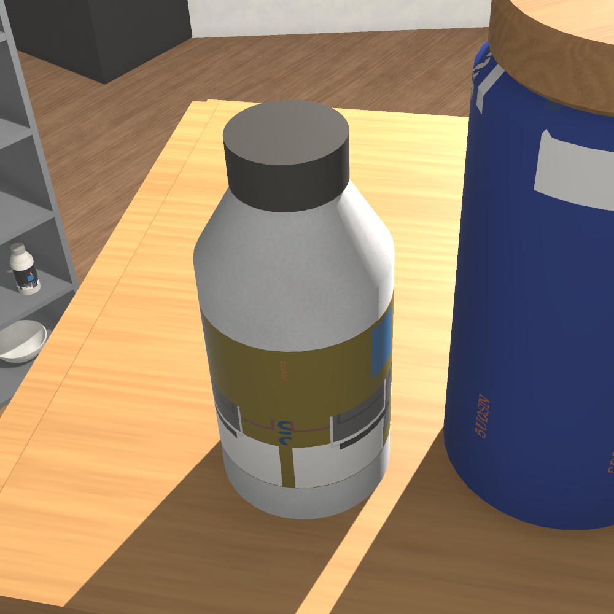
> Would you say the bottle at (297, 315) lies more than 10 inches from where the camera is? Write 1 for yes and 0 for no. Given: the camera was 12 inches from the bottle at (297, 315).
1
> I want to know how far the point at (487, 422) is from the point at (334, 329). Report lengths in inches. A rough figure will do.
3 inches
